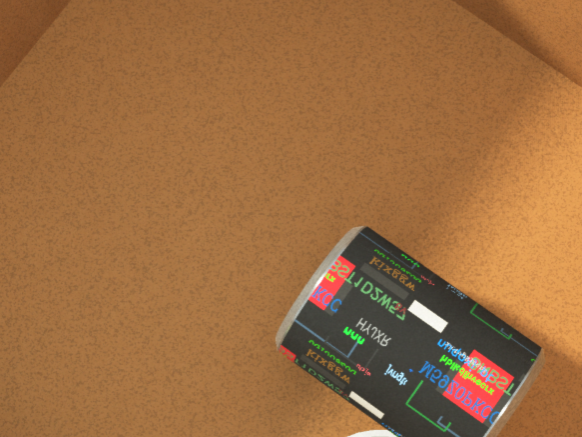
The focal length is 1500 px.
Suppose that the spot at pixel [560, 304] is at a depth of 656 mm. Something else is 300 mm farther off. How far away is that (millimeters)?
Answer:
It works out to 956 mm.
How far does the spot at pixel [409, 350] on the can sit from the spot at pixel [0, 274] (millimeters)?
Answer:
I get 189 mm.
